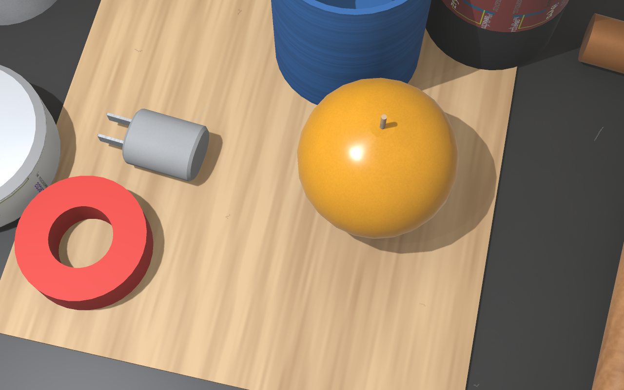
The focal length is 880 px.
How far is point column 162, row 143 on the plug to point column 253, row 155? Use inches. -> about 2 in
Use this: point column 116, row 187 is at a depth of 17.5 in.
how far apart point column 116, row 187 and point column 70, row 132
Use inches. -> about 2.1 in
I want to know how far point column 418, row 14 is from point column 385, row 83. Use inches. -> about 1.4 in
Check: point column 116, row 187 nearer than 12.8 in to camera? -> nope
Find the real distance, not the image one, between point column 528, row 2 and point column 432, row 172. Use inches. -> about 3.9 in
